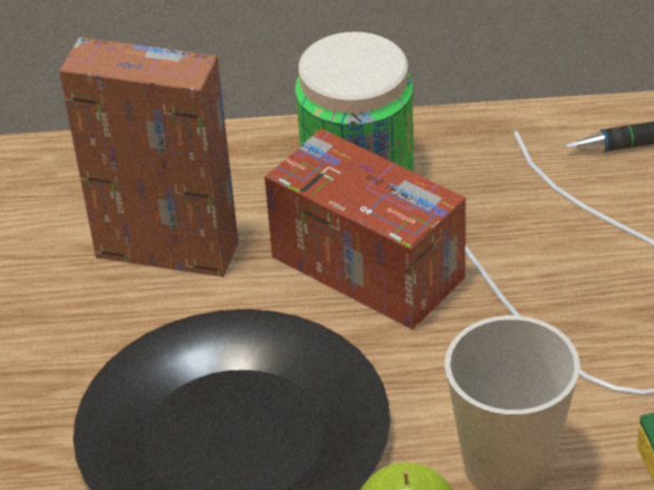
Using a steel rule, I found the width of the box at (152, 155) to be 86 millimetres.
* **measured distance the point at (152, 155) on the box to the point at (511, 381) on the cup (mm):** 241
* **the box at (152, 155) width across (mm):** 86
